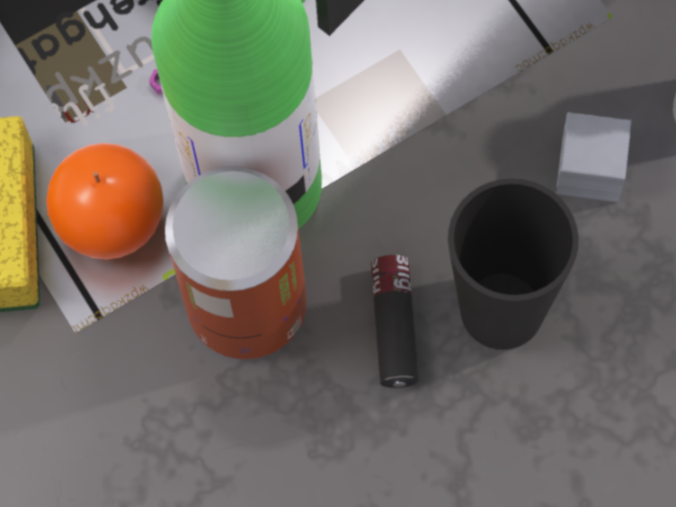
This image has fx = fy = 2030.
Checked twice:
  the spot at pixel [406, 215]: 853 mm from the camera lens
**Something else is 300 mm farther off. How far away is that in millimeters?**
1153 mm

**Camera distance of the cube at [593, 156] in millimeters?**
831 mm

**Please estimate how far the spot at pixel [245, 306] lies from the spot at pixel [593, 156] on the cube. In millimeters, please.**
165 mm

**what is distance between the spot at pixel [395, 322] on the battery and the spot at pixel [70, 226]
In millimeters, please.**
136 mm

